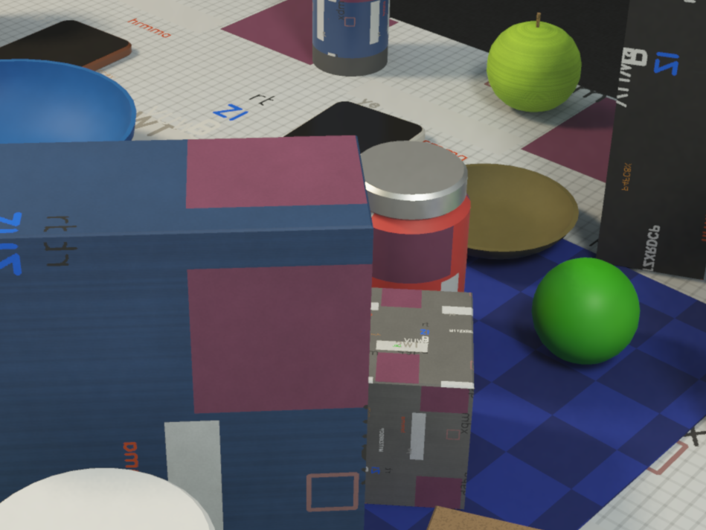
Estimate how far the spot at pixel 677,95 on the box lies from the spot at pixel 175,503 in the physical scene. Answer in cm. 43.5 centimeters.
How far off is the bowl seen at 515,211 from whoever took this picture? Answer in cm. 90.5 centimeters.
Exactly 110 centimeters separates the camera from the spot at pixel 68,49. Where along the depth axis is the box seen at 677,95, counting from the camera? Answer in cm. 80.8 centimeters.
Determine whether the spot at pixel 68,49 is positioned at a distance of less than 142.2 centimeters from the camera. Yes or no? Yes.
